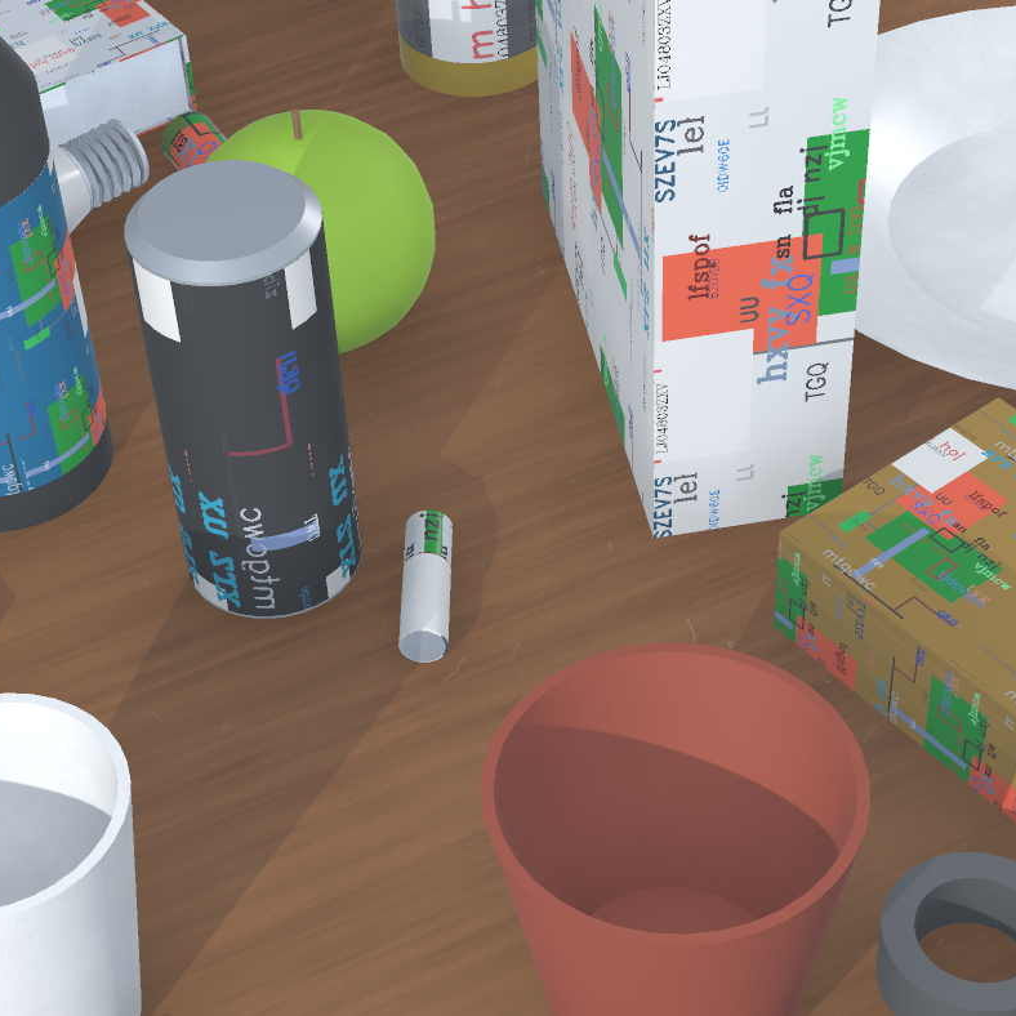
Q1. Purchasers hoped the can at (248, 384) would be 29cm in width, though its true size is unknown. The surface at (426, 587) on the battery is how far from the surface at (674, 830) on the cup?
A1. 12.1cm.

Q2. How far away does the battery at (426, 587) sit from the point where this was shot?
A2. 68.9cm.

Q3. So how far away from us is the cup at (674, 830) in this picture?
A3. 60.8cm.

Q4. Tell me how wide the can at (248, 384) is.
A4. 5.1cm.

